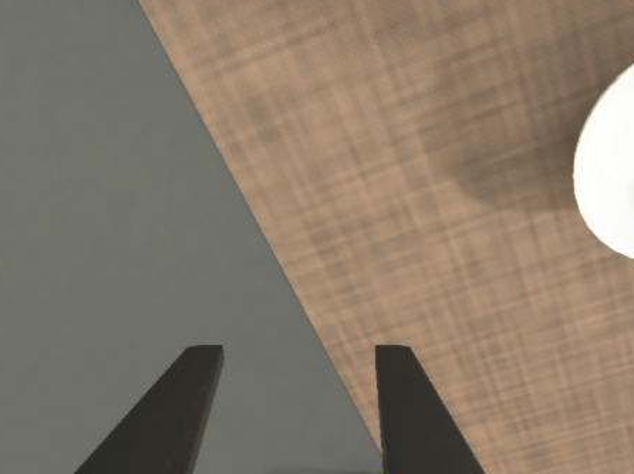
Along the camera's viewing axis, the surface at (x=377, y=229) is 20.6 centimetres out.
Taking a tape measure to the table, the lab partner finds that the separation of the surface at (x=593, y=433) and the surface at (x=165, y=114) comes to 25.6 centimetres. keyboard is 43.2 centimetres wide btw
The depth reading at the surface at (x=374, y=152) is 19 centimetres.
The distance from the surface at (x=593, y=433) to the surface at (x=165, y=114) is 25.6 centimetres.
